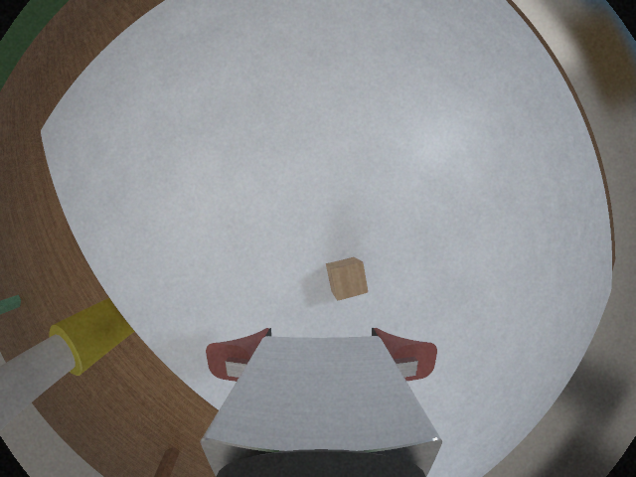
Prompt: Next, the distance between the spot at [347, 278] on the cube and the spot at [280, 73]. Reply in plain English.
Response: Straight-line distance, the spot at [347, 278] on the cube to the spot at [280, 73]: 22.9 cm.

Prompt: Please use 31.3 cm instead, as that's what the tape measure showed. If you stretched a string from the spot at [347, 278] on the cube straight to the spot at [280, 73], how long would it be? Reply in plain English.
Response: The direct distance between the spot at [347, 278] on the cube and the spot at [280, 73] works out to 31.3 cm.

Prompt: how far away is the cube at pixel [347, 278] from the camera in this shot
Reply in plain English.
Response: Relative to the camera, the cube at pixel [347, 278] sits at a depth of 27.9 cm.

